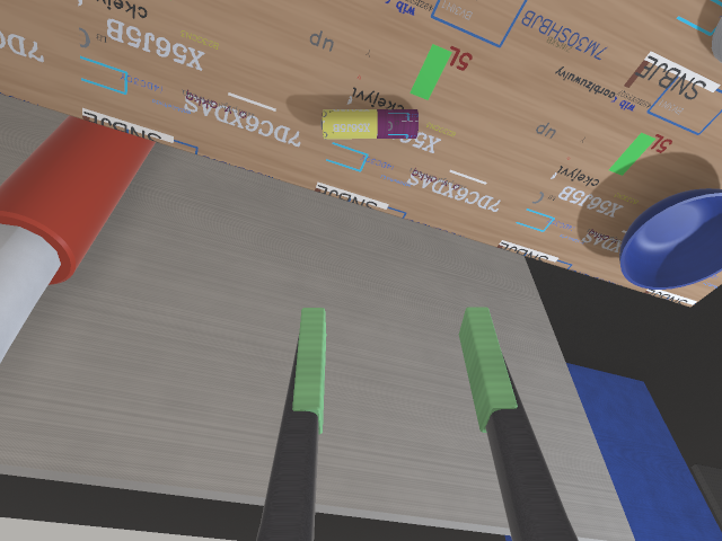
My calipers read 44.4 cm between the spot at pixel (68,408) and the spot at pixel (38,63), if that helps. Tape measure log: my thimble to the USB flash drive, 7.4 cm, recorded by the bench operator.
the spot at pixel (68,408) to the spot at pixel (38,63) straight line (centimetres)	44.4
